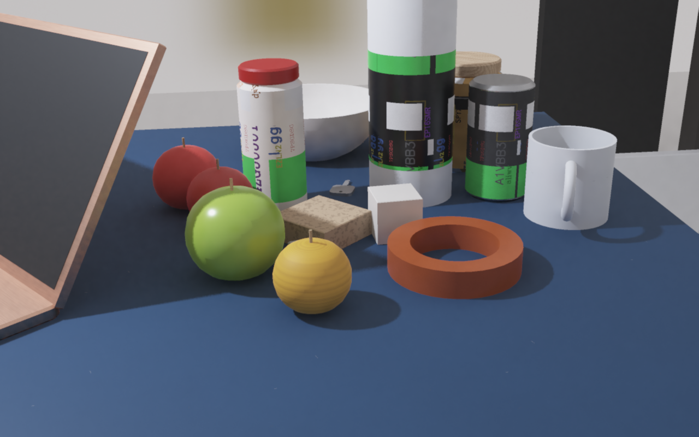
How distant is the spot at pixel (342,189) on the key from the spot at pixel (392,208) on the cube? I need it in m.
Roughly 0.147m.

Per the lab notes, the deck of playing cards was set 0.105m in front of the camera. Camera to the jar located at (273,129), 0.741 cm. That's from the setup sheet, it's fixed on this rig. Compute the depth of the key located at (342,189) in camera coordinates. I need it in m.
Roughly 0.842m.

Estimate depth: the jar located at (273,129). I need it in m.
About 0.741m, going by the photo. Is 0.741 cm a typo?

